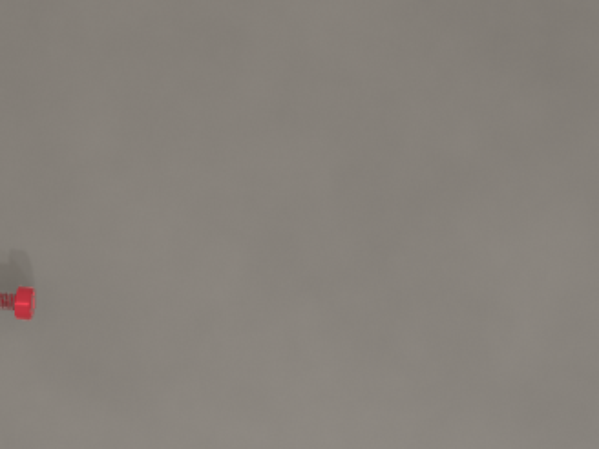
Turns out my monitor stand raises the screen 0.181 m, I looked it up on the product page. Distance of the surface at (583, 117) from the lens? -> 0.324 m
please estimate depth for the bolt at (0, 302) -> 0.29 m
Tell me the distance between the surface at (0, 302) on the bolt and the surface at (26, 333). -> 0.016 m
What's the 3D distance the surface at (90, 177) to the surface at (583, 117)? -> 0.169 m
